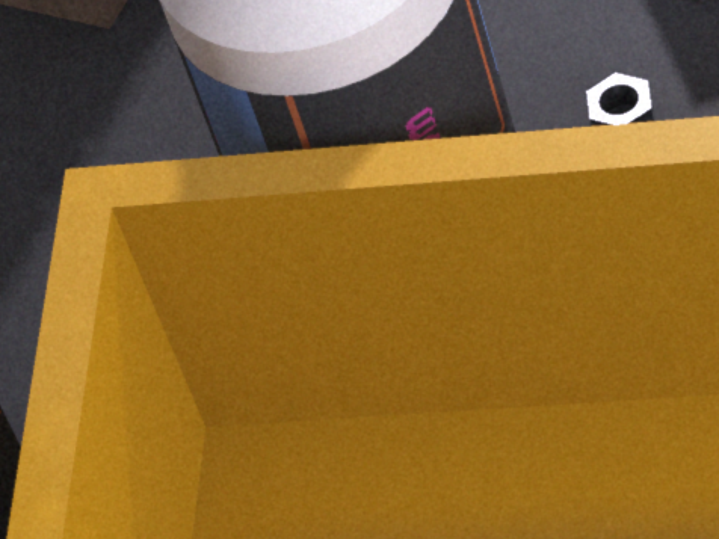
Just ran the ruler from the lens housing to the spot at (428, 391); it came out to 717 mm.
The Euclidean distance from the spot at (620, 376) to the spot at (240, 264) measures 79 mm.
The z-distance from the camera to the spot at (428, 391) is 717 mm.
